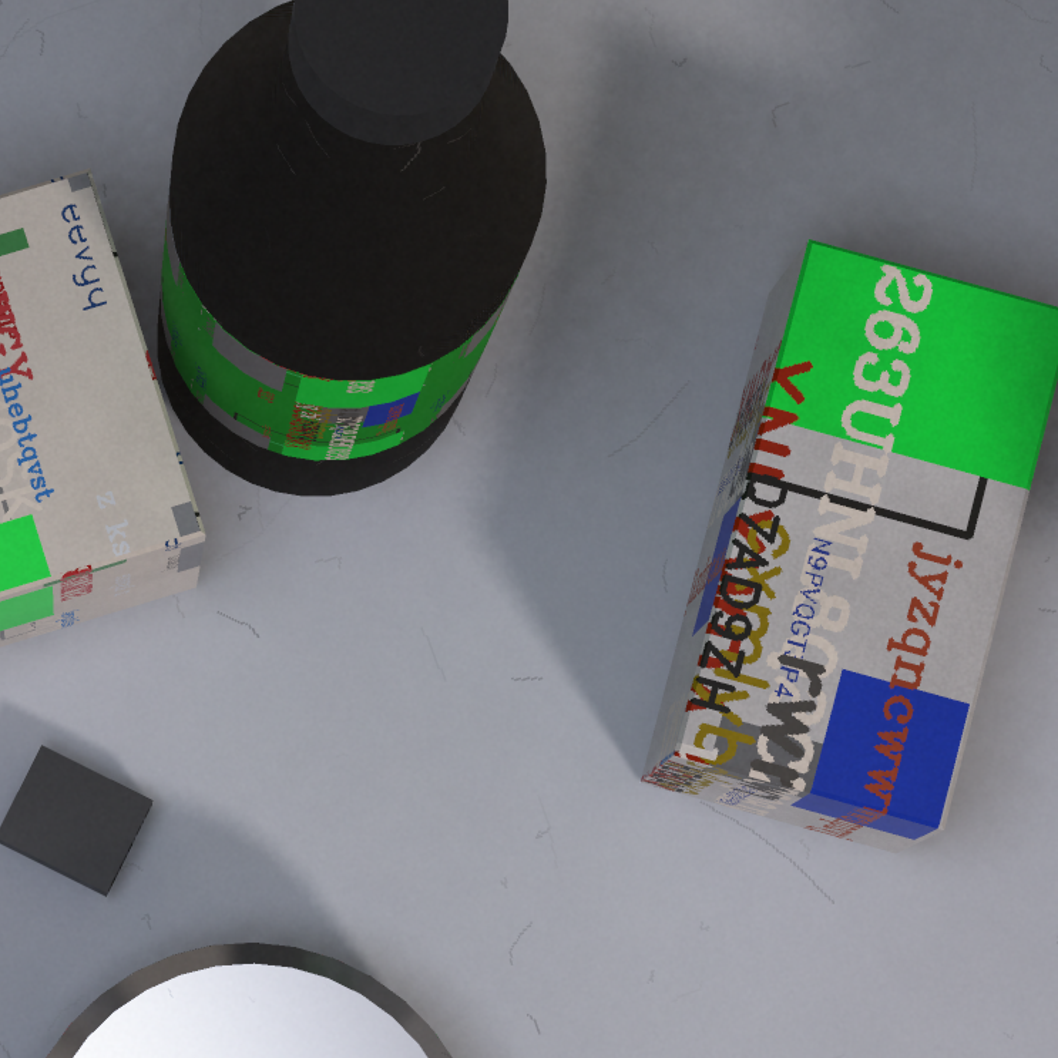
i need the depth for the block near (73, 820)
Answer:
32.5 inches.
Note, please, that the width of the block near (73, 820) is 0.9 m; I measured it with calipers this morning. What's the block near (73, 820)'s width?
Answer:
Roughly 0.9 inches. The 0.9 m figure must have the wrong number or unit.
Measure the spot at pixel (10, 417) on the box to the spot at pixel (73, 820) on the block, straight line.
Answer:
3.4 inches.
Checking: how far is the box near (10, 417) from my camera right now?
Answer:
30.7 inches.
